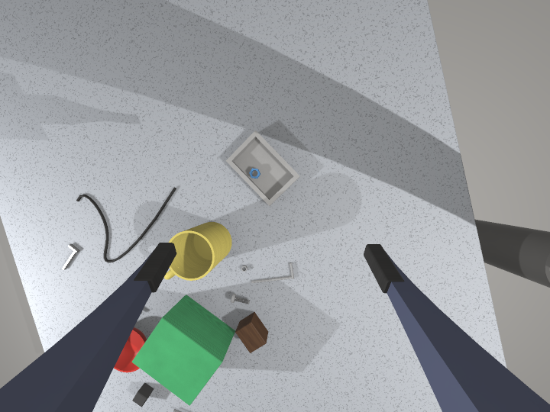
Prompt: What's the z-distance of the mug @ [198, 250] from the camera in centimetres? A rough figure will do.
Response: 40

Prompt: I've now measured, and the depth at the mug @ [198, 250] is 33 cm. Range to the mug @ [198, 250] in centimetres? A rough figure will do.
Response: 33

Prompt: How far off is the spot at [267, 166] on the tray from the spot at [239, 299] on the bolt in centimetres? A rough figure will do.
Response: 20

